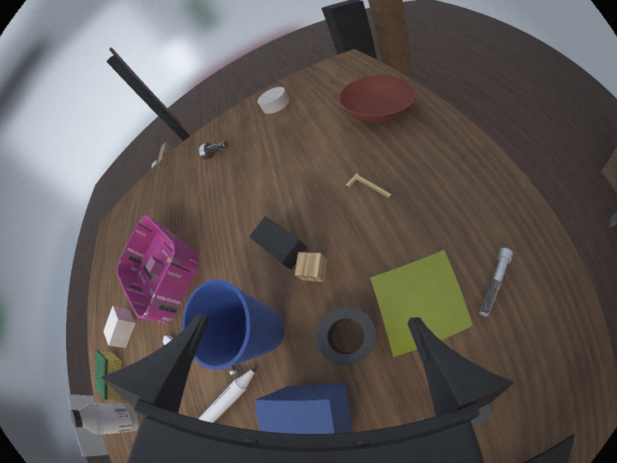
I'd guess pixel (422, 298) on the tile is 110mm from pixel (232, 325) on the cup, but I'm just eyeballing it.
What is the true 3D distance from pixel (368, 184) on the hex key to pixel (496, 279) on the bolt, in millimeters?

169mm.

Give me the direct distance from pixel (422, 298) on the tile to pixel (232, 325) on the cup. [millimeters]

188mm.

